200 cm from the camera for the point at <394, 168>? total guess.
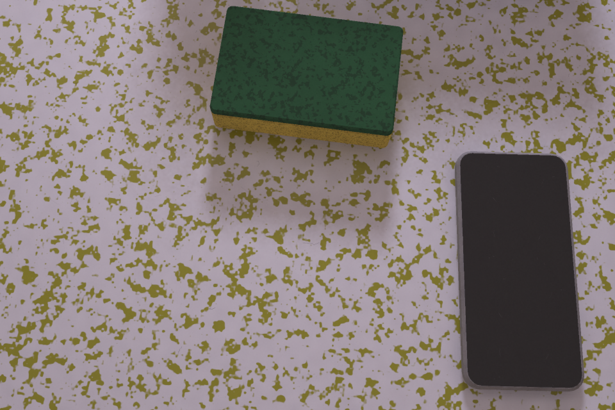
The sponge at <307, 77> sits 43.9 cm from the camera.
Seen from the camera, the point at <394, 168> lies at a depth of 45.4 cm.
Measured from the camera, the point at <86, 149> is 45.4 cm away.
